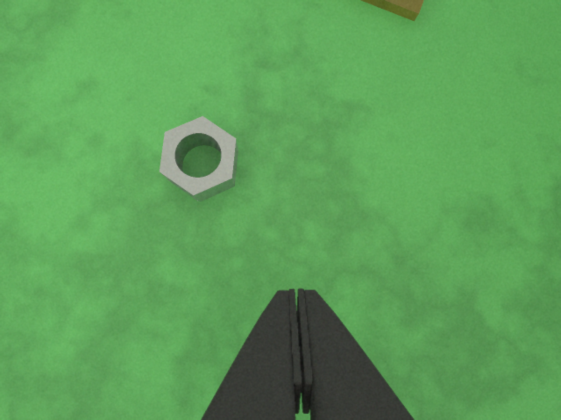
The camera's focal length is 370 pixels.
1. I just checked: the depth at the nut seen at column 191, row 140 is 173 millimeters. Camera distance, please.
173 millimeters
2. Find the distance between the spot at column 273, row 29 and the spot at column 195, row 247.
121 millimeters
